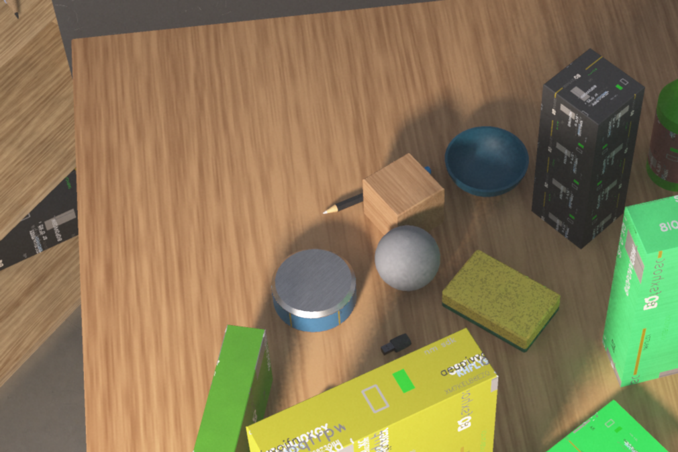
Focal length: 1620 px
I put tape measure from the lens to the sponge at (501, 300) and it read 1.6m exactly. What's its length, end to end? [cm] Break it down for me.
Depth ≈ 160.0 cm (given)
Edge pixels: (456, 274), (546, 326)
Apparent size = sqrt((546 - 456)^2 + (326 - 274)^2) = 104 px
Physical size = depth * apparent size / focal length = 160.0 * 104 / 1620 = 10.3 cm
